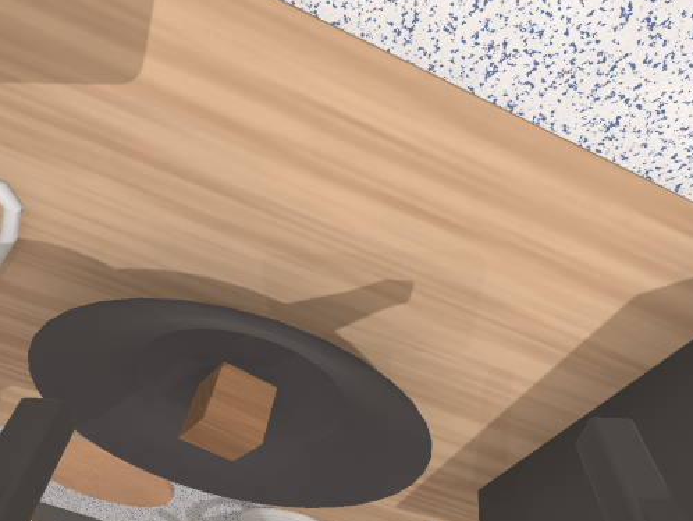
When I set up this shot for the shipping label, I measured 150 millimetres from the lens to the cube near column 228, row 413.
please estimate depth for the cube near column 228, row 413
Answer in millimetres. The depth is 150 millimetres.
